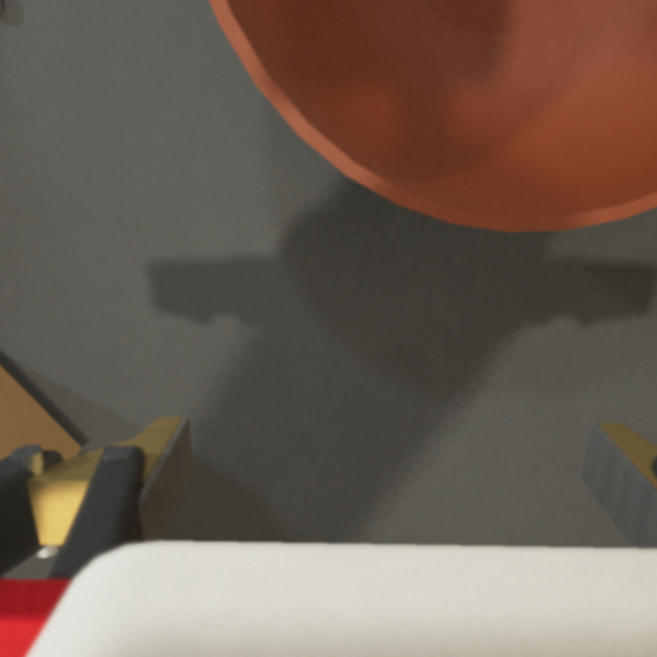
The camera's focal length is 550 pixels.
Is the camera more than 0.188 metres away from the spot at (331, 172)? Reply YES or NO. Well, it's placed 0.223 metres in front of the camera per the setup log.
YES
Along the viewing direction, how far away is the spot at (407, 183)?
0.163 metres
